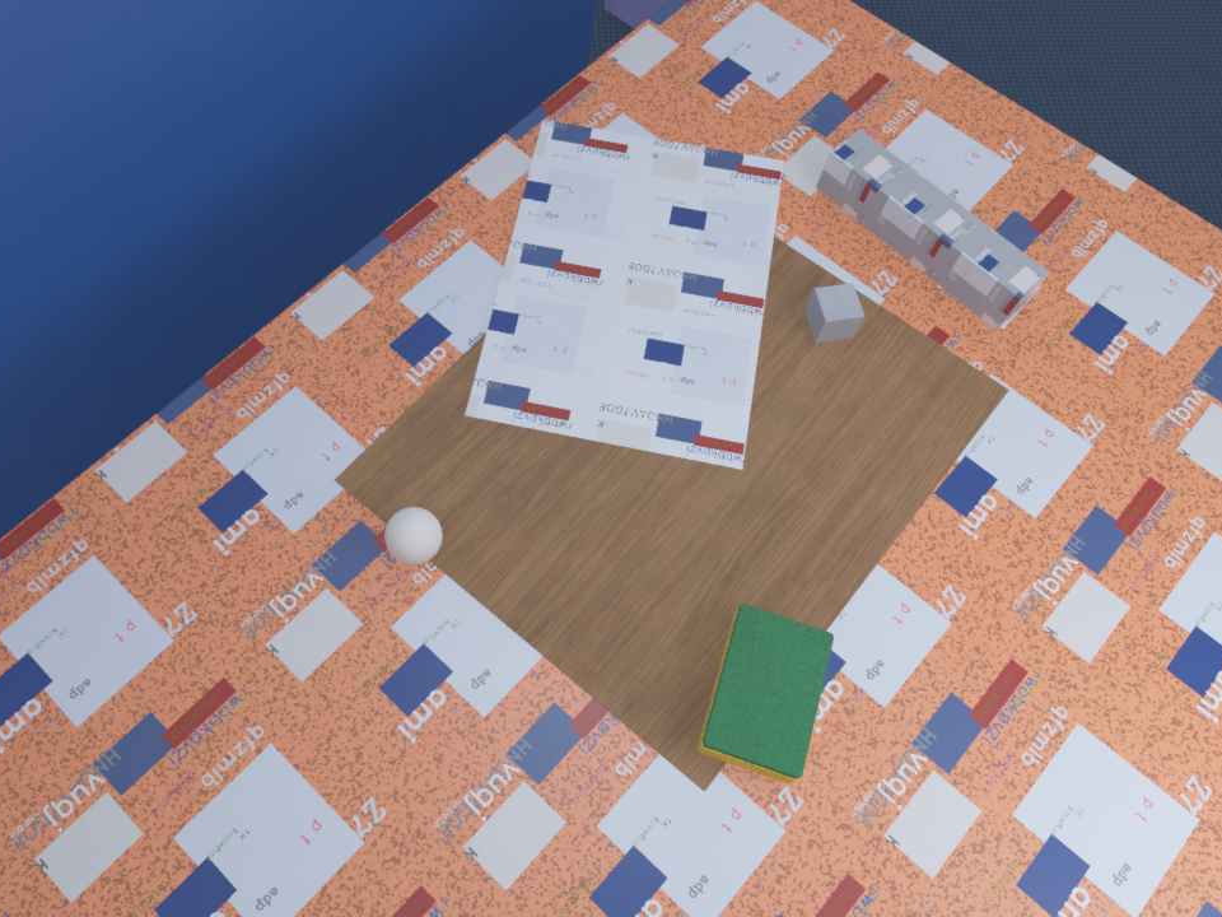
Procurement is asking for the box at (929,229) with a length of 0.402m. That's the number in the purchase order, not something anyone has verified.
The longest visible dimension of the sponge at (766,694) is 0.102m.
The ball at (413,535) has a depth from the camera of 0.731m.
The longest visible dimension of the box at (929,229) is 0.191m.
